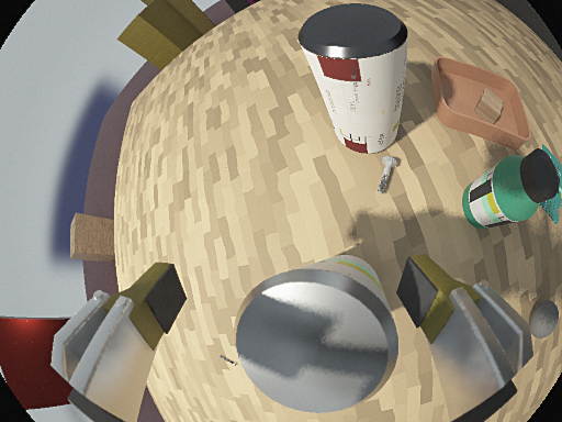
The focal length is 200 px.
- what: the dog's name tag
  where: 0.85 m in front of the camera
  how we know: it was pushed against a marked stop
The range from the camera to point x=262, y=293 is 0.068 m.
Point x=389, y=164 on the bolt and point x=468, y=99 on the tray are 0.145 m apart.
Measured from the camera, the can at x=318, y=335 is 0.057 m away.
